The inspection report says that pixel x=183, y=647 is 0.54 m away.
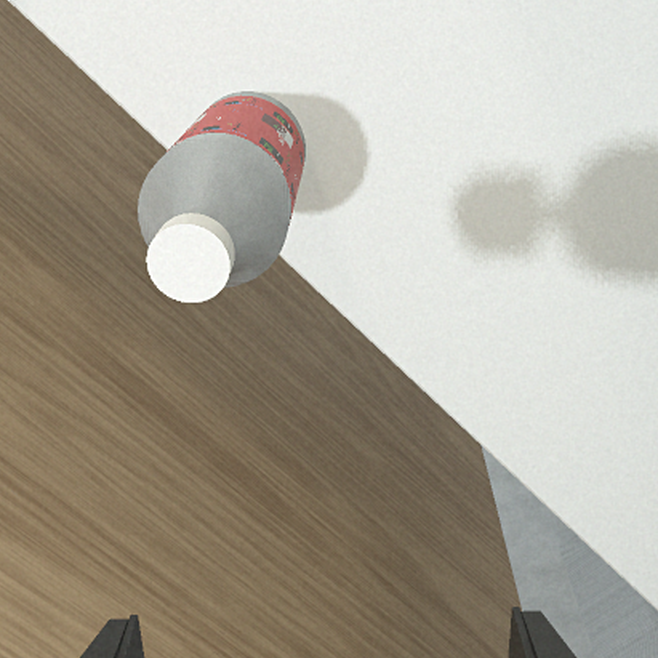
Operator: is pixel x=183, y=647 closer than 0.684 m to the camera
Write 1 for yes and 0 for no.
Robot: 1
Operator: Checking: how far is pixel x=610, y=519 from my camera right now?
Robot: 0.565 m
